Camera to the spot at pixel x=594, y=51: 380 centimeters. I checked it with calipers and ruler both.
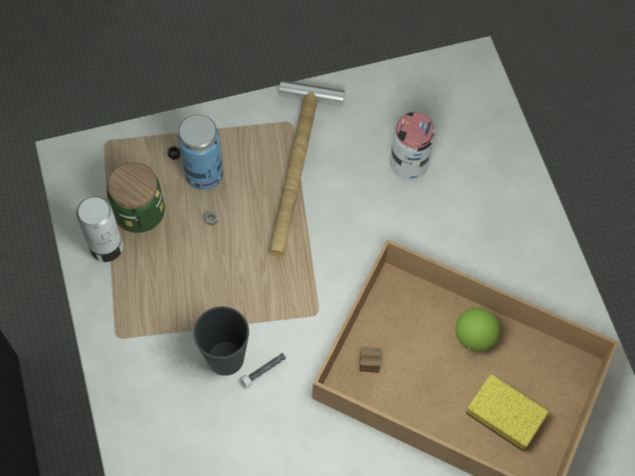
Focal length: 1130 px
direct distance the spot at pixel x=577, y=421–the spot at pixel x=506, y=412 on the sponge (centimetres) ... 14
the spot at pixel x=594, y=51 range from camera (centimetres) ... 380
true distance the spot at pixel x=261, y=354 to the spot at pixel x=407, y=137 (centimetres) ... 50
